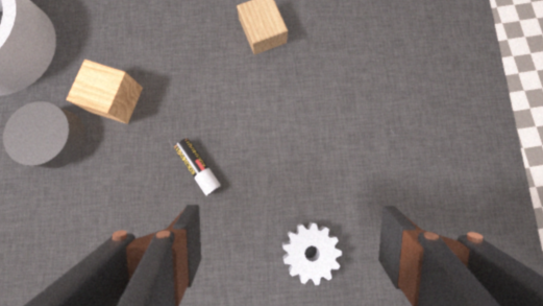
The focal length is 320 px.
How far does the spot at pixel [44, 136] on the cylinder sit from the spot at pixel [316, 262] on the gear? 238 mm.
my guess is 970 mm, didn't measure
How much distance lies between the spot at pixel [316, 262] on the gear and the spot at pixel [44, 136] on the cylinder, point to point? 238 mm.
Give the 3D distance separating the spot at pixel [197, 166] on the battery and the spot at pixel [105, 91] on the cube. 93 mm.
